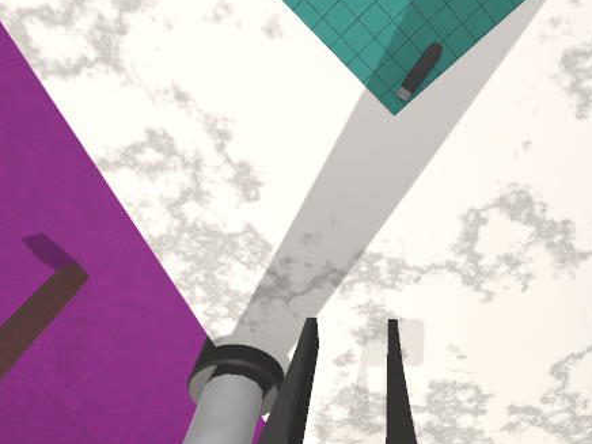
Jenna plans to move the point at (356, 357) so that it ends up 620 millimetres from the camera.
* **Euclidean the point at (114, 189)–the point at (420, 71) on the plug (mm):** 250
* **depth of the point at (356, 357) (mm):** 446
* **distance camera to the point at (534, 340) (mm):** 402
